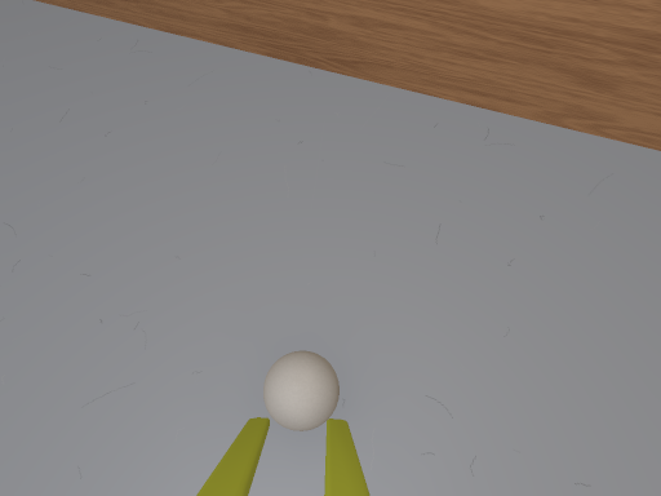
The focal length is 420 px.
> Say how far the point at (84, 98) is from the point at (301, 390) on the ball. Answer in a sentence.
Taking depth into account, the point at (301, 390) on the ball and the point at (84, 98) are 8.7 in apart.
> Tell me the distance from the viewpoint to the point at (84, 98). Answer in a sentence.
The point at (84, 98) has a depth from the camera of 9.8 in.
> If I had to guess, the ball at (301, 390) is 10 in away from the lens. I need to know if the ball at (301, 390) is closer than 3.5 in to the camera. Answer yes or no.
no
